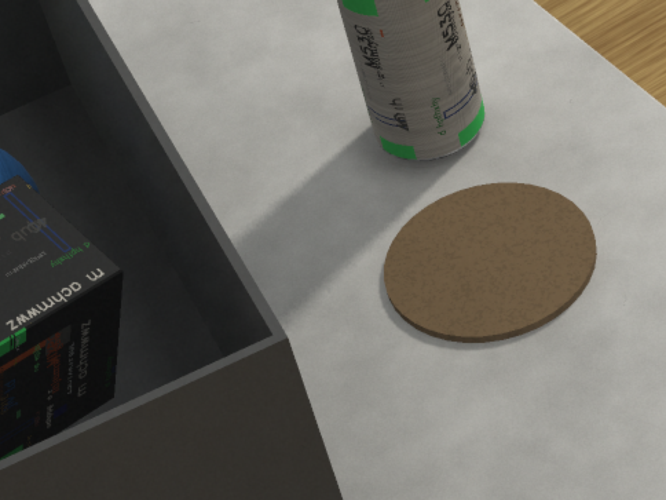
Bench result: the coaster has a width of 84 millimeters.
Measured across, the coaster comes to 84 millimeters.
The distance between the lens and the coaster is 995 millimeters.
